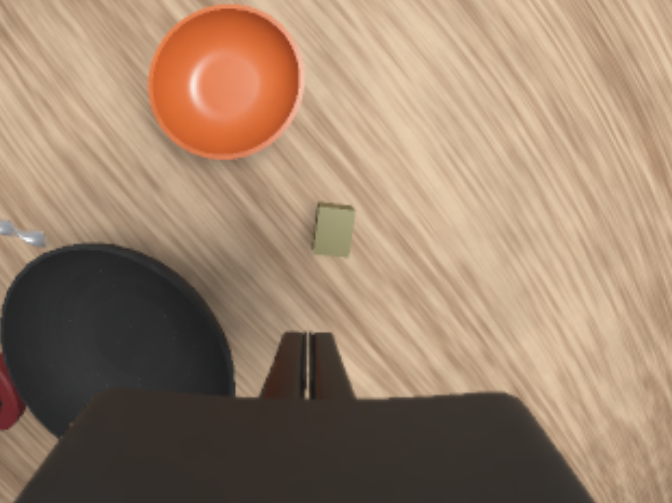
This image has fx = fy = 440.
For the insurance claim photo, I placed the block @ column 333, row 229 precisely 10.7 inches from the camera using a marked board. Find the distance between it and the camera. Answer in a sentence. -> The depth is 10.7 inches.
